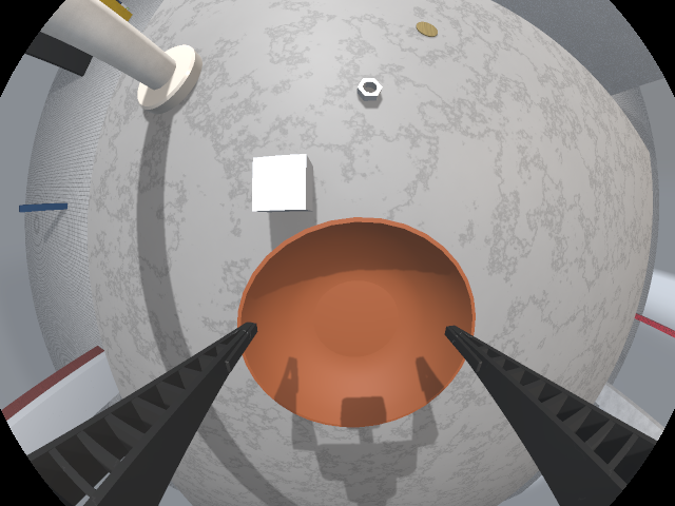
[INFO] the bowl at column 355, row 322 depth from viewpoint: 0.2 m
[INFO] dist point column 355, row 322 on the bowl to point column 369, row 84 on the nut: 0.22 m
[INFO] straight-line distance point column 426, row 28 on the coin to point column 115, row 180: 0.41 m
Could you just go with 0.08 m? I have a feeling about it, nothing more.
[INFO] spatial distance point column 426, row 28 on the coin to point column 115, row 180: 0.41 m
